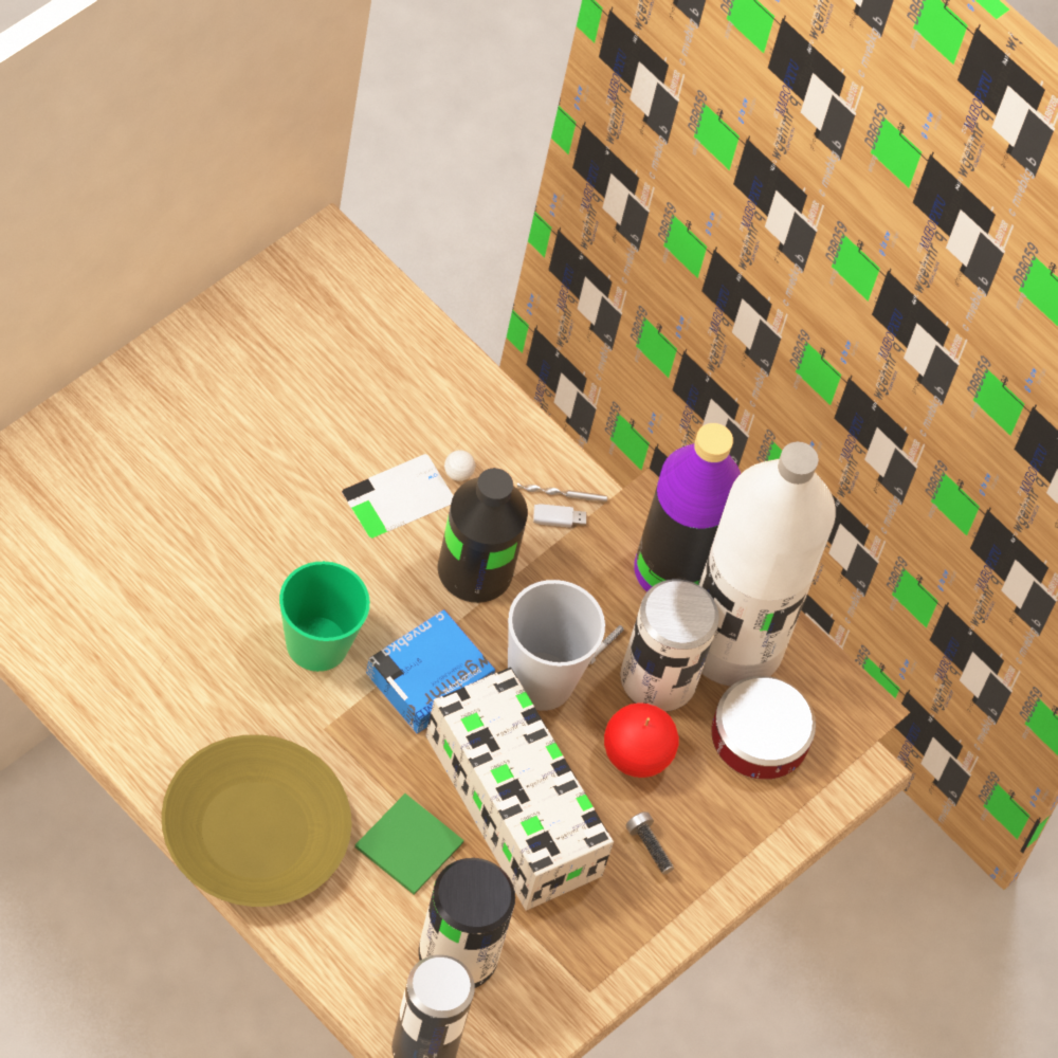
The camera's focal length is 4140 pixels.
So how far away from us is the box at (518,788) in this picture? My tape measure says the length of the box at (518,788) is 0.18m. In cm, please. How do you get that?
True span = 18.0 cm (as stated)
Opposite edges: (461, 687), (575, 886)
Span in pixels = sqrt((575 - 461)^2 + (886 - 687)^2) = 229 px
Depth = focal length * true span / span in pixels = 4140 * 18.0 / 229 = 325.4 cm
